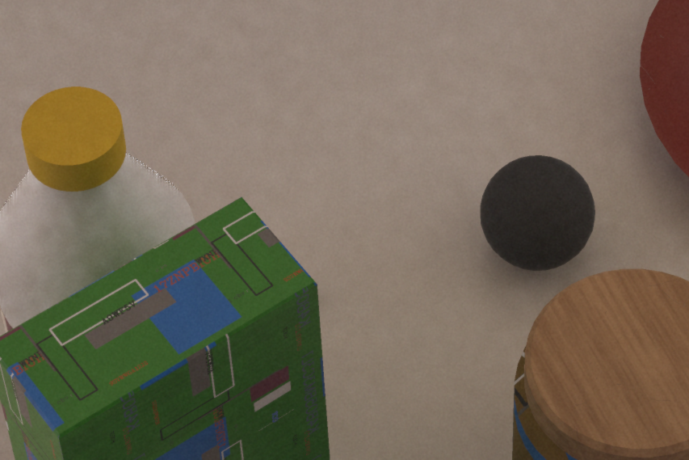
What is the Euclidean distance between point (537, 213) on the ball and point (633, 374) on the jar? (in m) 0.123m
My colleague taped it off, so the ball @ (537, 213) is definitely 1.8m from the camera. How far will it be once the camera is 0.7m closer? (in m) 1.1m
